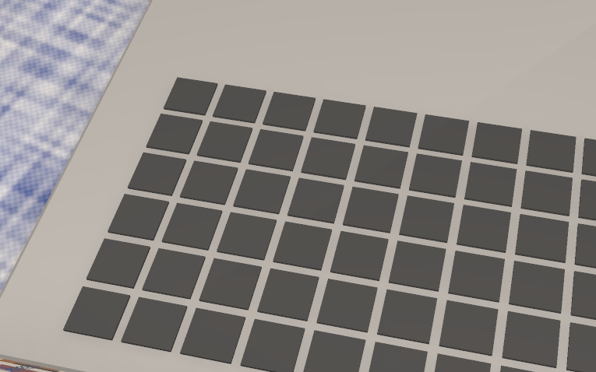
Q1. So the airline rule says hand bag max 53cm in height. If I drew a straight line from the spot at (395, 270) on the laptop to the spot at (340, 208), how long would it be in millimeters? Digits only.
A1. 31

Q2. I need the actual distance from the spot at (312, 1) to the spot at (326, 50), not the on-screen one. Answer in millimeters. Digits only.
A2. 29

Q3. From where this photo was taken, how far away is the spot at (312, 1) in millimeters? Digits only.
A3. 368

